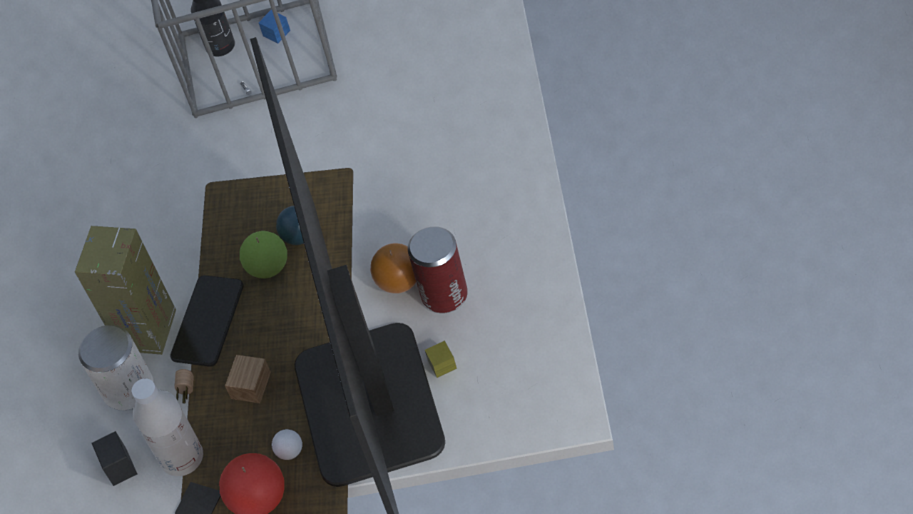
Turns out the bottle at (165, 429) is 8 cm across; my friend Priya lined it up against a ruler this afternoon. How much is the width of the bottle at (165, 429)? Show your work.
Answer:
Real size ≈ 8.0 cm (your figure)
There's nothing to calculate: the width is 8.0 cm.
